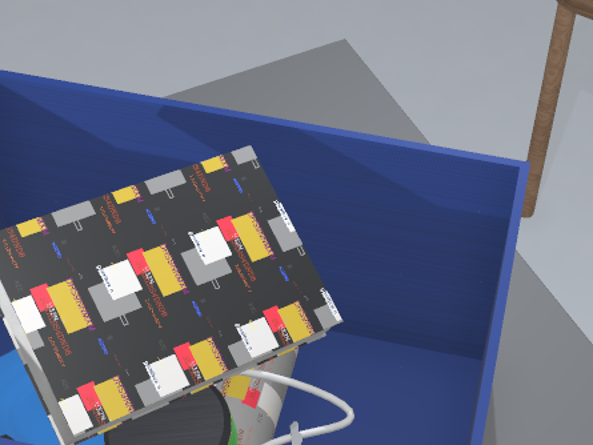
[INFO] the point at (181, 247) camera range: 893 millimeters
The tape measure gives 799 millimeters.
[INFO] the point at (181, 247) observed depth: 799 millimeters
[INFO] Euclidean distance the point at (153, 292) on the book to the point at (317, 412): 217 millimeters
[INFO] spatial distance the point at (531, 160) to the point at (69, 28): 818 millimeters
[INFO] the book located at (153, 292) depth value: 781 millimeters
